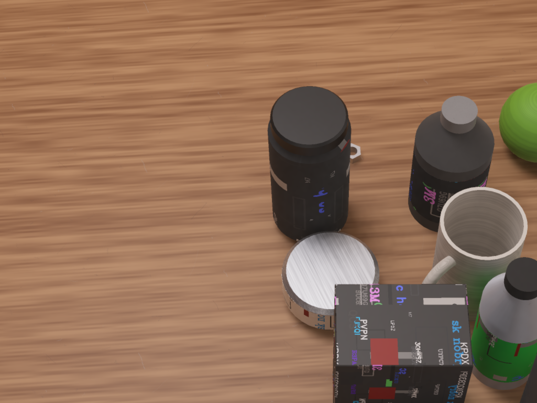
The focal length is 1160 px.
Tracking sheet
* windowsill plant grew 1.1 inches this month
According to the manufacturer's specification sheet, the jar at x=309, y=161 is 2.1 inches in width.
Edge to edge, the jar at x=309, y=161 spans 2.1 inches.
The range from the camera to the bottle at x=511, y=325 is 27.6 inches.
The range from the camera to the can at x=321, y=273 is 31.2 inches.
